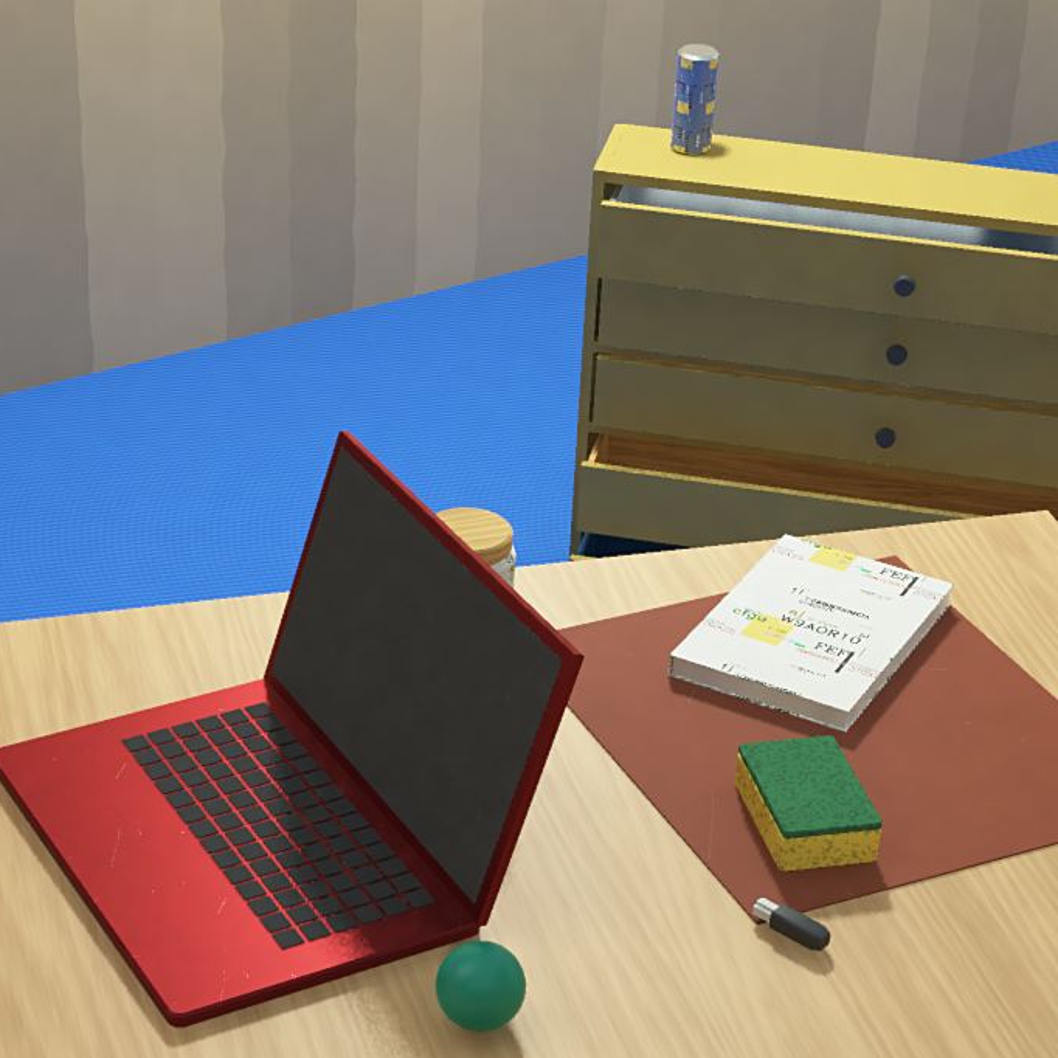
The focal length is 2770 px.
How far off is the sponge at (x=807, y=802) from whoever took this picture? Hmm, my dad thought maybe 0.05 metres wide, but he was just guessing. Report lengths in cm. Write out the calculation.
Physical span ~ 8.4 cm
Opposite edges: (748, 809), (868, 796)
Apparent span = sqrt((868 - 748)**2 + (809 - 796)**2) = 121 px
Distance from the camera = focal length * physical span / apparent span = 2770 * 8.4 / 121 = 192.3 cm
